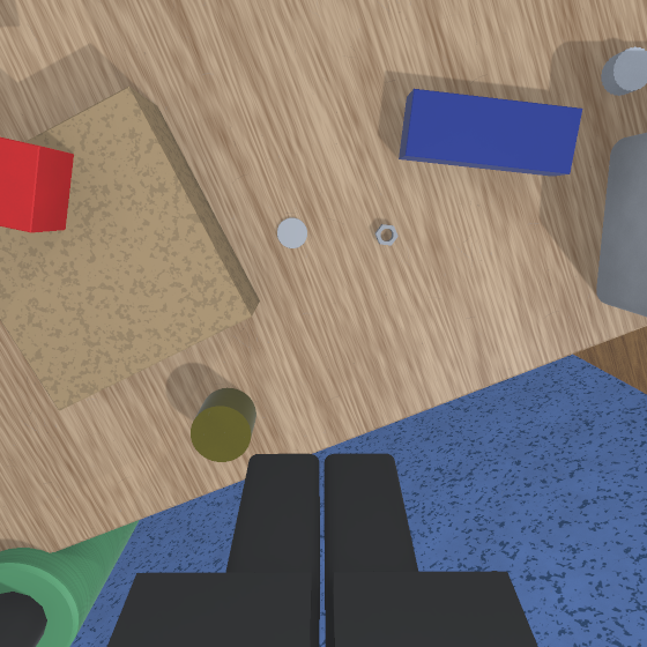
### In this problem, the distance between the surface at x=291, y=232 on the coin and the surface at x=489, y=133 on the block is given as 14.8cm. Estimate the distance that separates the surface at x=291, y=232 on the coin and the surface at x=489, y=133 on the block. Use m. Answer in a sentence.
The distance from the surface at x=291, y=232 on the coin to the surface at x=489, y=133 on the block is 0.148 m.

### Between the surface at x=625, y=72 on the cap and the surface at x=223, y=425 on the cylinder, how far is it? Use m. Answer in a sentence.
The direct distance between the surface at x=223, y=425 on the cylinder and the surface at x=625, y=72 on the cap works out to 0.362 m.

